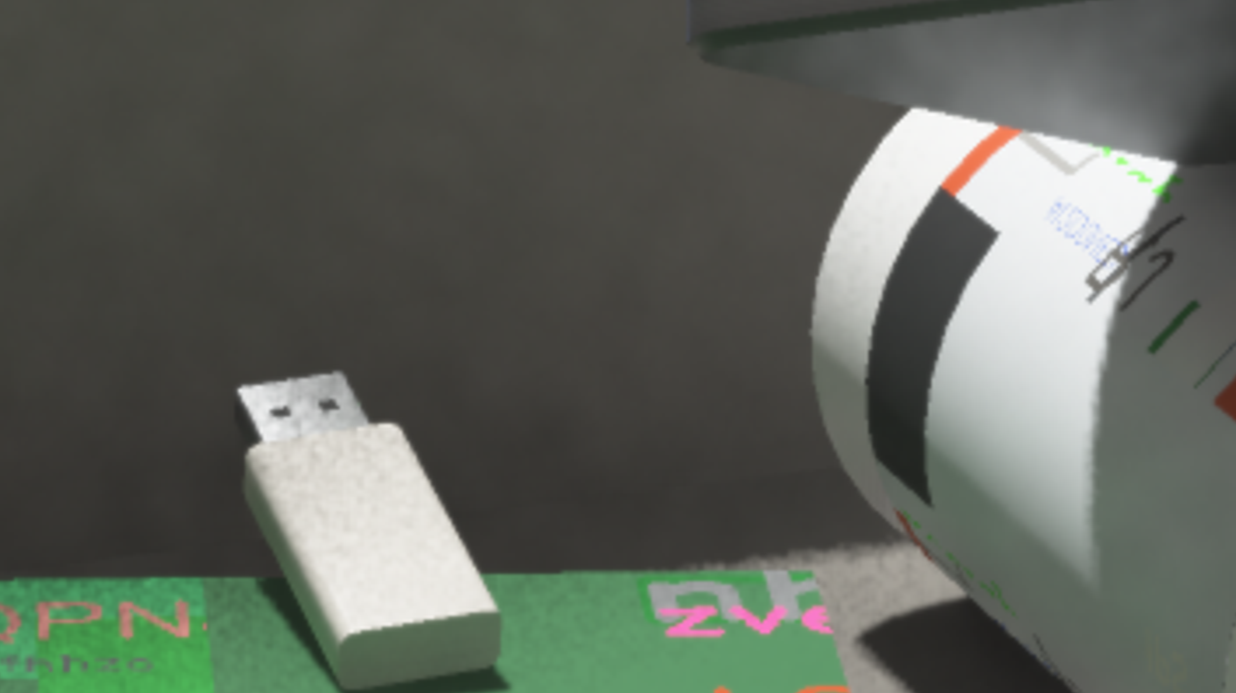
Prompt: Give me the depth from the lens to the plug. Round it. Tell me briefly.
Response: Roughly 78 cm from the viewpoint.

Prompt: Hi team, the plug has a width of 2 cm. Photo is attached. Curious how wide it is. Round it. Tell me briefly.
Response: 2 cm wide.

